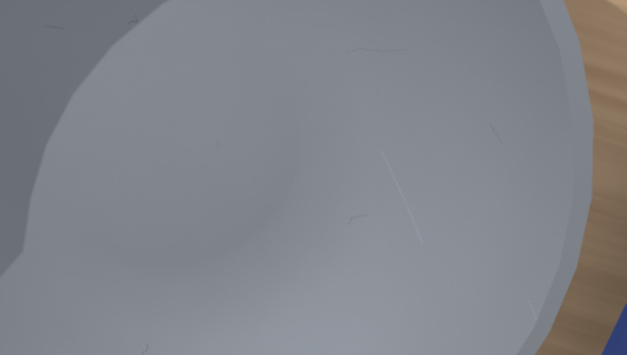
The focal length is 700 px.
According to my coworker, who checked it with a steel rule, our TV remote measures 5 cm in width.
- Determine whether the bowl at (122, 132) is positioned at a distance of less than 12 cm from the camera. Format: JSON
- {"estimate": false}
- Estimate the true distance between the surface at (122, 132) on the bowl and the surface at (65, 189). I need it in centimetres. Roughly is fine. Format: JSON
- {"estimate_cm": 2}
